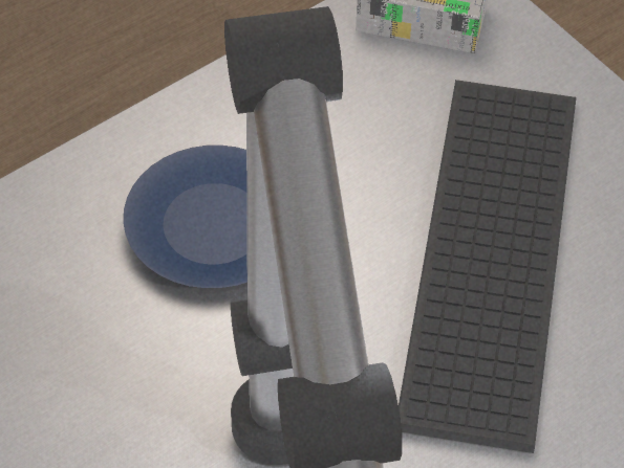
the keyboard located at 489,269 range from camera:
172.1 cm
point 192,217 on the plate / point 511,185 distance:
32.5 cm
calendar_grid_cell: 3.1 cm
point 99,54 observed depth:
291.9 cm
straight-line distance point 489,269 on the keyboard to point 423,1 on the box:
33 cm
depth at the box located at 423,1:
187.8 cm
